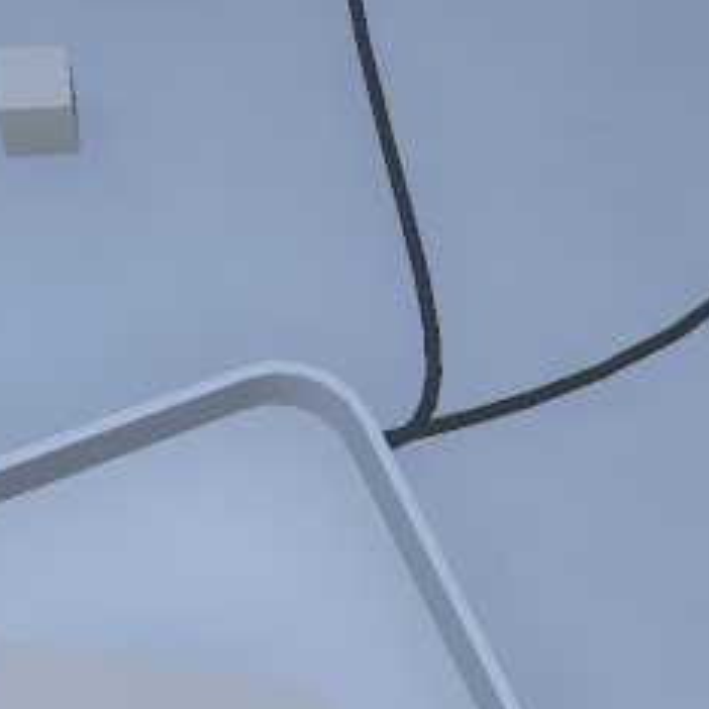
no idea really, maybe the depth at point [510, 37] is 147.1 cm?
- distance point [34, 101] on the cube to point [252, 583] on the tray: 15.2 cm
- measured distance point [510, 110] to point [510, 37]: 3.1 cm
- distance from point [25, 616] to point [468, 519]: 12.3 cm
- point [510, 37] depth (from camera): 35.6 cm
